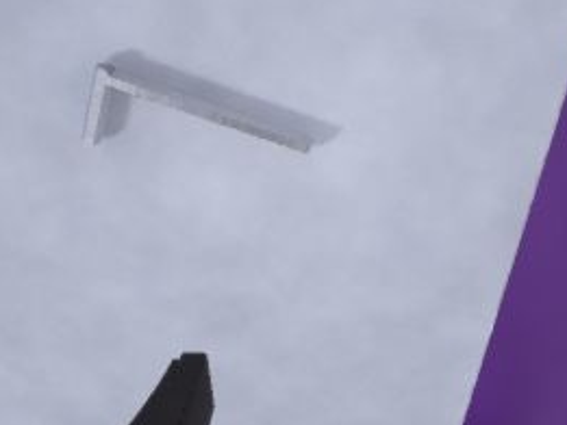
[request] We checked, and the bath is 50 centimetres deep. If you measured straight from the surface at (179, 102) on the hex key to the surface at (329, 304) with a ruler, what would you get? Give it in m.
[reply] My estimate is 0.113m.
